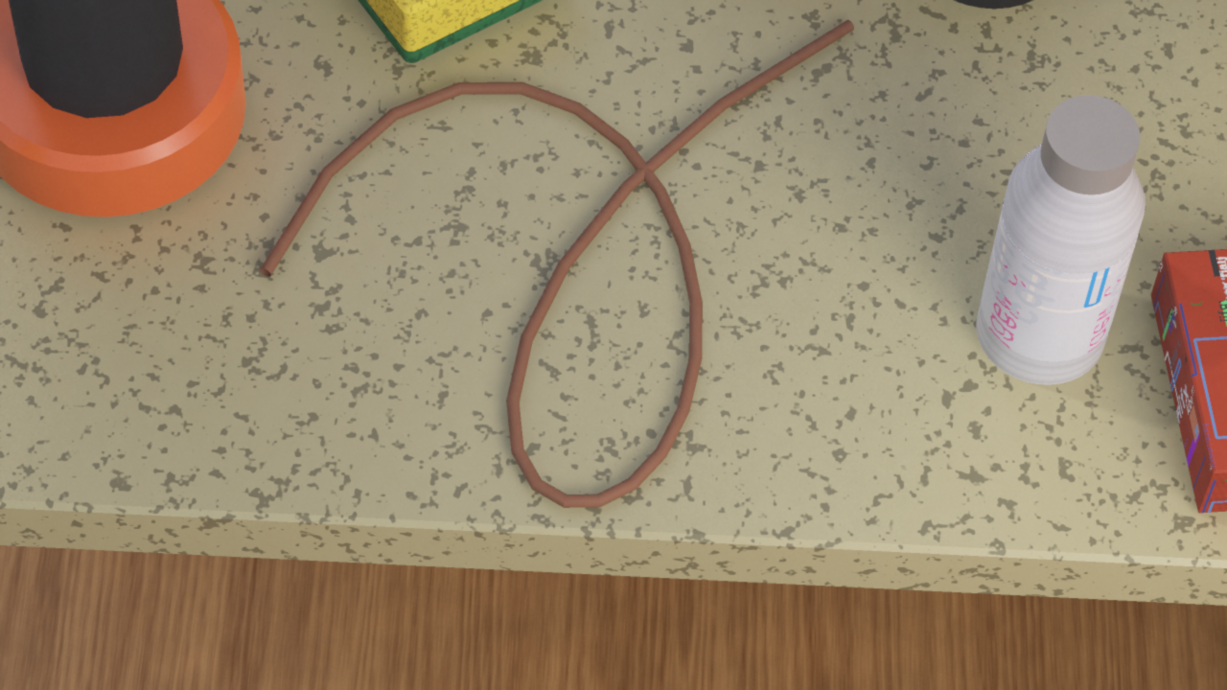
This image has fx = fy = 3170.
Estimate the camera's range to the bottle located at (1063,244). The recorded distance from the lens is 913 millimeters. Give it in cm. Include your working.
Depth ≈ 91.3 cm (as stated)
No estimate is needed, so the answer is 91.3 cm.
